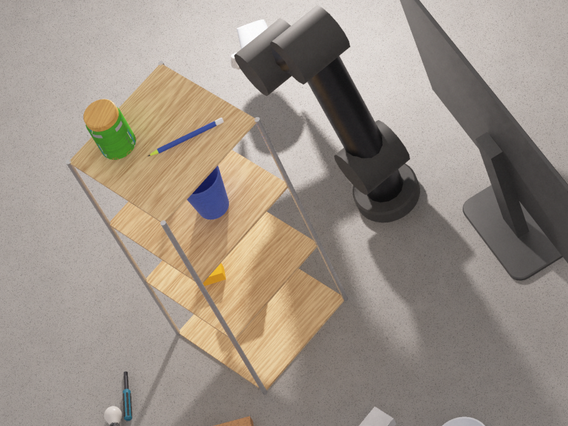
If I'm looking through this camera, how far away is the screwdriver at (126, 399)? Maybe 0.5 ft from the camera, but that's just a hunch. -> 12.8 ft
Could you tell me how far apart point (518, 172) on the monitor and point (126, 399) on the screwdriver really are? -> 2.9 ft
